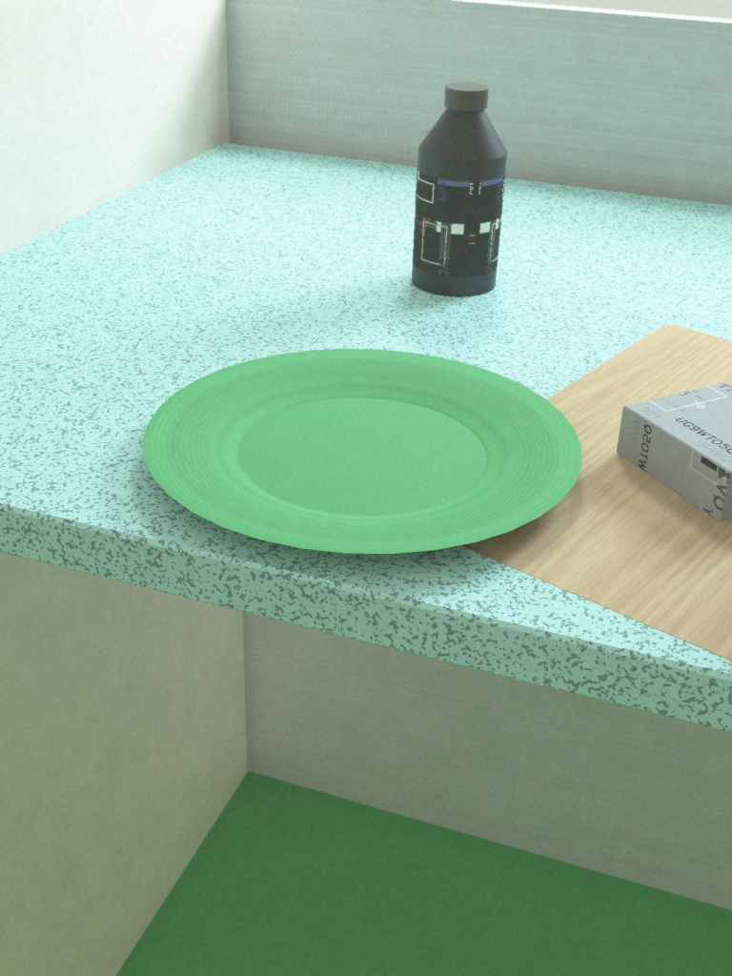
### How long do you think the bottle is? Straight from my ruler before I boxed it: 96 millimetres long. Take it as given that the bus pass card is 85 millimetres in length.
96 millimetres

